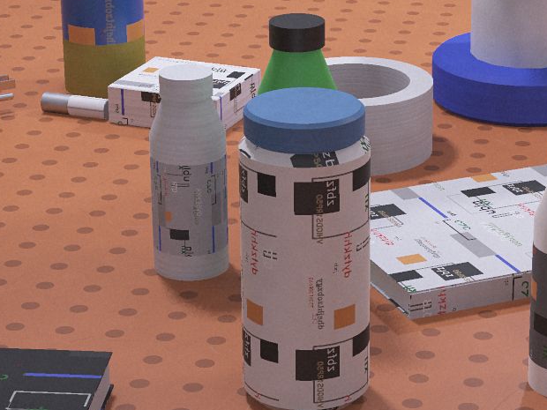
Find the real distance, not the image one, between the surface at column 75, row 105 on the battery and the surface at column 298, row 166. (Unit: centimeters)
49.7 cm
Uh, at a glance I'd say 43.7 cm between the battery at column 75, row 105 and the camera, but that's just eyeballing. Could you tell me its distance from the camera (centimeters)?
138 cm
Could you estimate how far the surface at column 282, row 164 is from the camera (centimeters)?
91.1 cm
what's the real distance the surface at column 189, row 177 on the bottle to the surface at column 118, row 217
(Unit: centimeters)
12.6 cm
